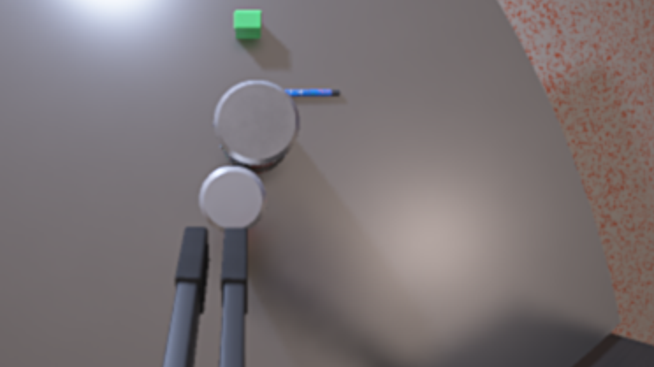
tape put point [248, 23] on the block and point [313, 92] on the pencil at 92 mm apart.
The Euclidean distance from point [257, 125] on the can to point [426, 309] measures 262 mm.
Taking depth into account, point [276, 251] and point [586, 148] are 1264 mm apart.
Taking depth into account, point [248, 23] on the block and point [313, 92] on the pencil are 92 mm apart.
